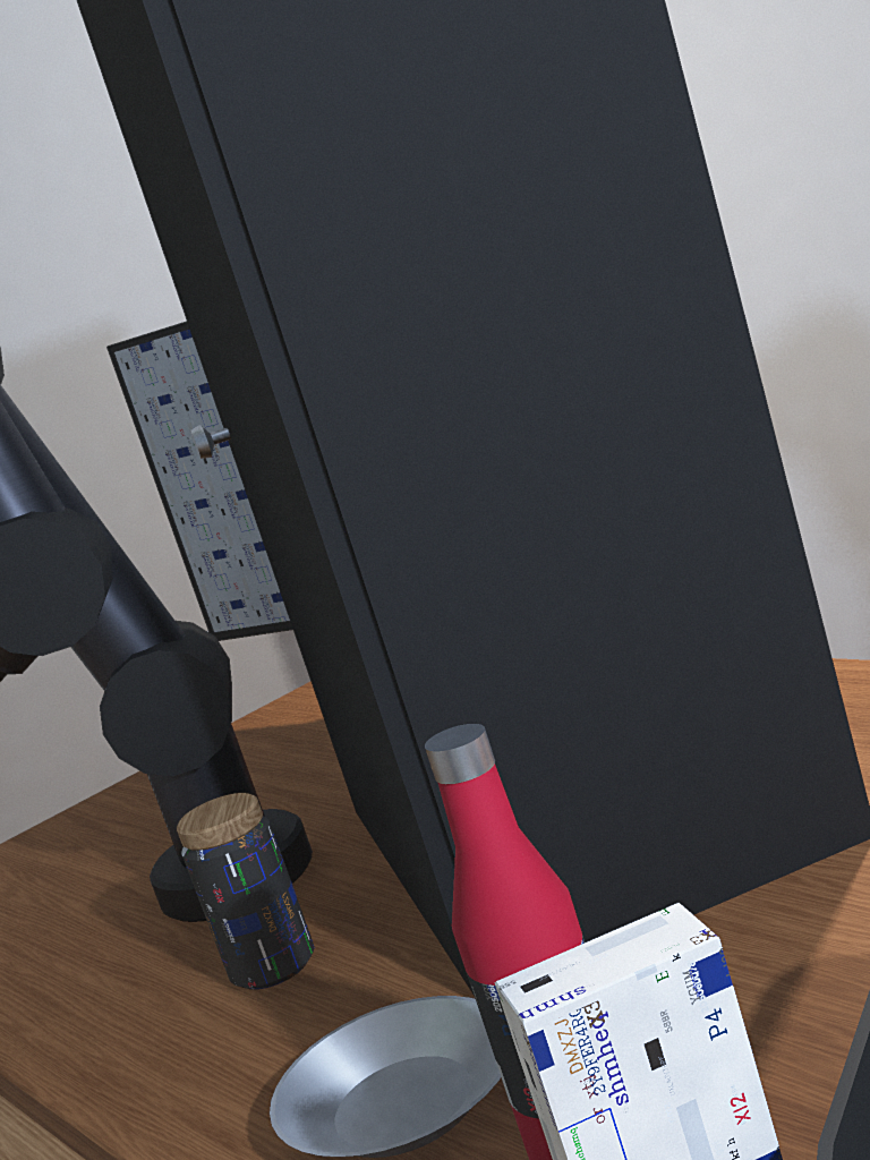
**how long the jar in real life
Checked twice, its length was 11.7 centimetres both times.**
11.7 centimetres

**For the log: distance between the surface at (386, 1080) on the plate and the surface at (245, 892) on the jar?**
16.6 centimetres

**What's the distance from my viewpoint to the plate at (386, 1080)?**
72.7 centimetres

